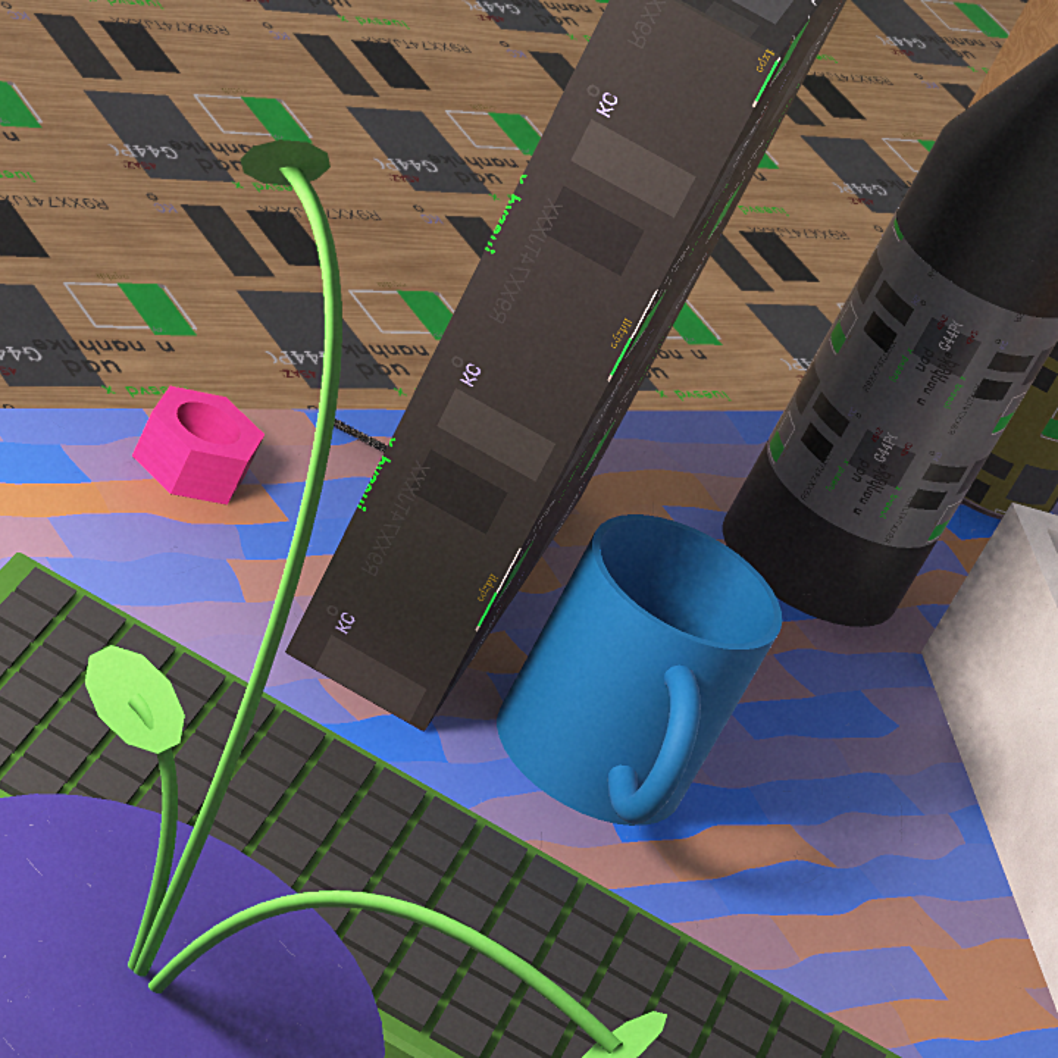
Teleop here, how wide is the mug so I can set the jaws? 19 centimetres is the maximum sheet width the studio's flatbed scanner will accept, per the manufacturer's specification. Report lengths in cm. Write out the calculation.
Depth ≈ 133.3 cm
Edges: (548, 619), (727, 721)
Size in the image = sqrt((727 - 548)^2 + (721 - 619)^2) = 206 px
Focal length ≈ 3930 px
Actual size = depth * size in the image / focal length = 133.3 * 206 / 3930 = 7.0 cm
